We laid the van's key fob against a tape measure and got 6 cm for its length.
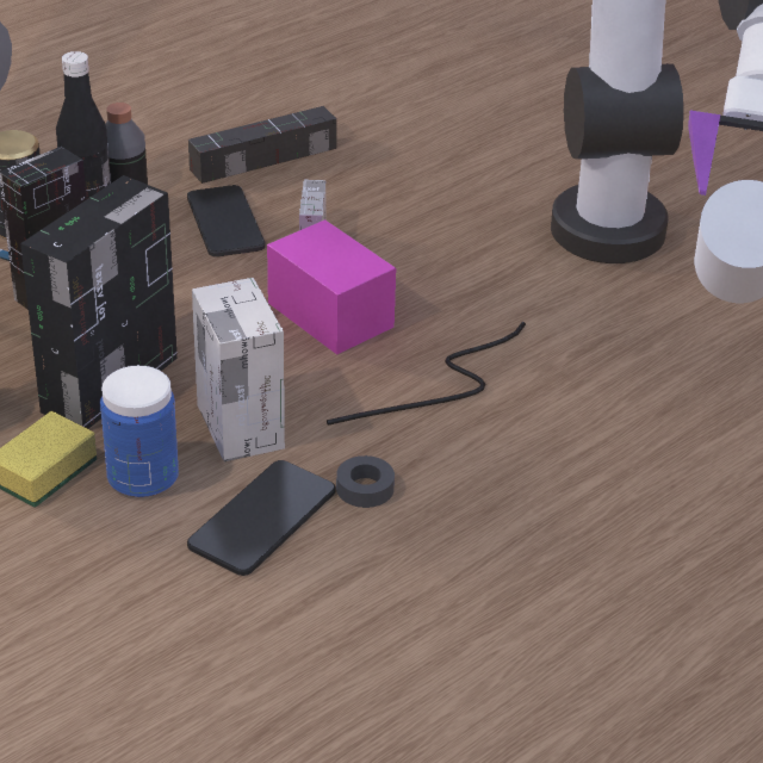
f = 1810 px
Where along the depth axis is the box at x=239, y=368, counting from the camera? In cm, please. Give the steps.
Actual span ~ 18.5 cm
Opposite edges: (236, 281), (244, 457)
Span in the image = sqrt((244 - 236)**2 + (457 - 281)**2) = 176 px
Distance from the camera = focal length * actual span / span in the image = 1810 * 18.5 / 176 = 190.3 cm
